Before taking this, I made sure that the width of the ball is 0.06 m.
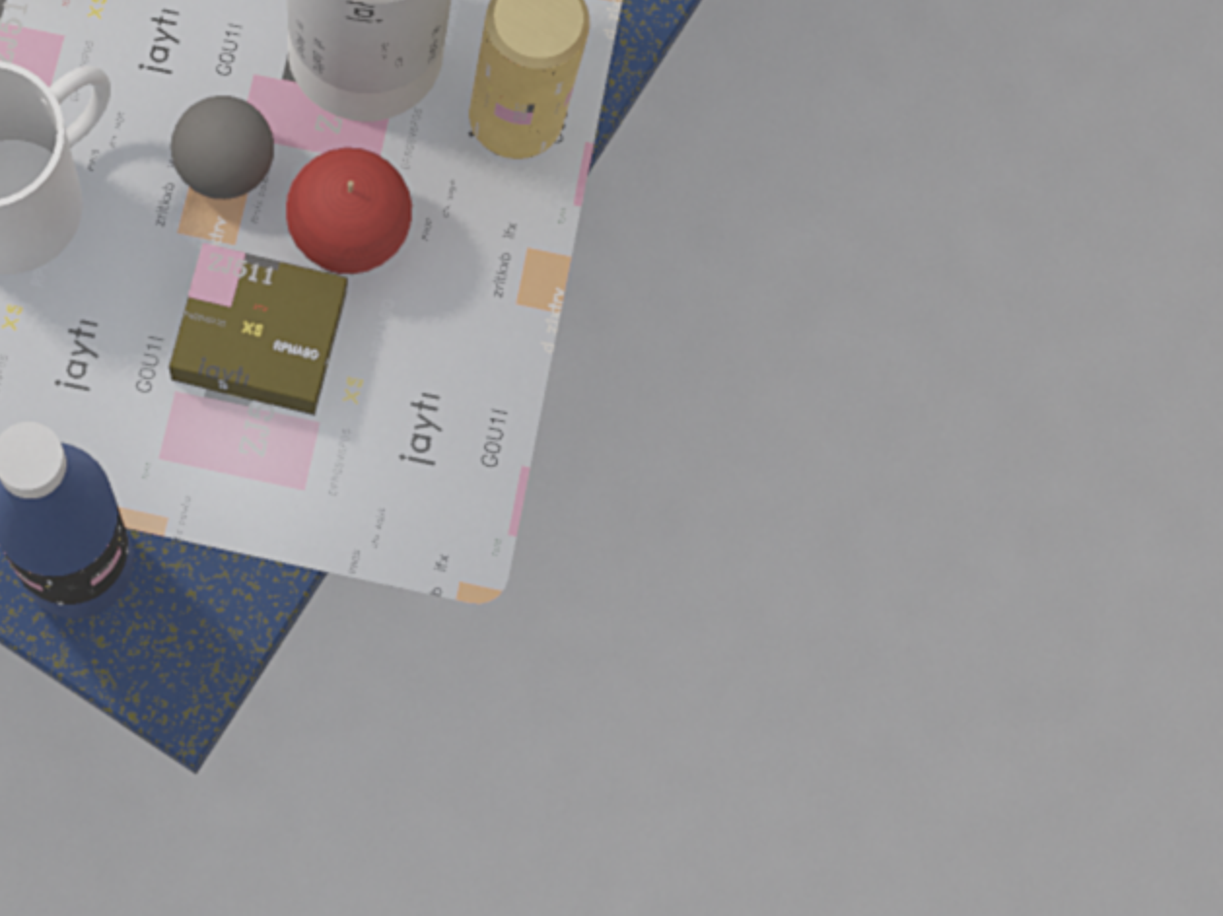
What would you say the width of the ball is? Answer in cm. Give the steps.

True span = 6.0 cm (as stated)
Answer: 6.0 cm
